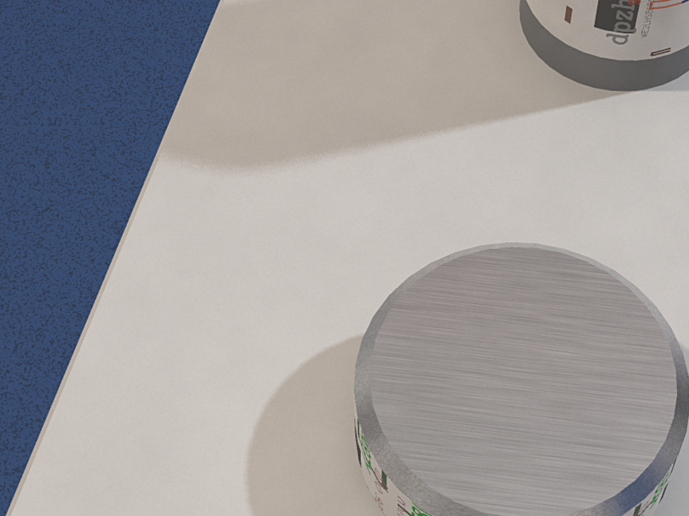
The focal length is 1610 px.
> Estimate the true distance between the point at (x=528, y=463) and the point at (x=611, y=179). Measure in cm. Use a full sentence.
Going straight from the point at (x=528, y=463) to the point at (x=611, y=179) covers 11.9 centimetres.
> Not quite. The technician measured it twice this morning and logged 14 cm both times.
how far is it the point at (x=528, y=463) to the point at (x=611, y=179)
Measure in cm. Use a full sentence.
The straight-line distance between the point at (x=528, y=463) and the point at (x=611, y=179) is 14 centimetres.
